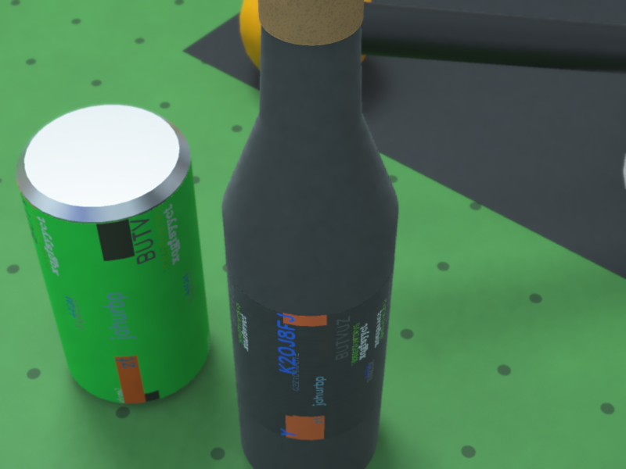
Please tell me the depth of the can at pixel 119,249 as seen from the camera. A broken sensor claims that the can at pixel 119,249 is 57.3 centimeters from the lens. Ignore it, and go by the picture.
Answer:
38.3 centimeters
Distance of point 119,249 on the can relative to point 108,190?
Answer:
2.3 centimeters
